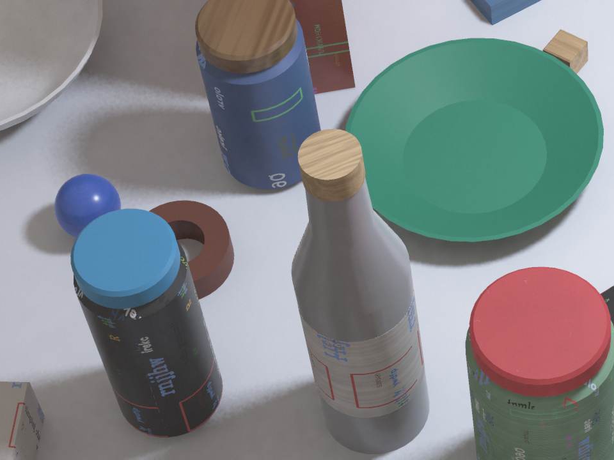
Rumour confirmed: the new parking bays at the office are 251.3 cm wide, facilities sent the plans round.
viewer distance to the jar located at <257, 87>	114.1 cm.
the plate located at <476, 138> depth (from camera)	122.4 cm.
